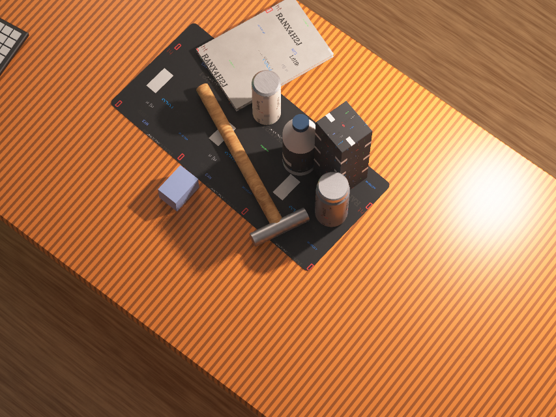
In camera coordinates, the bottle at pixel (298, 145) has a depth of 3.2 m.
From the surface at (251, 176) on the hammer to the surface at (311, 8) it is 1 m.
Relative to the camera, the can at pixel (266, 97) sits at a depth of 3.2 m.
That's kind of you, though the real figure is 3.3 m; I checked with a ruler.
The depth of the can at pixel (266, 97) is 3.3 m.
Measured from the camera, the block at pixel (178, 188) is 3.3 m away.
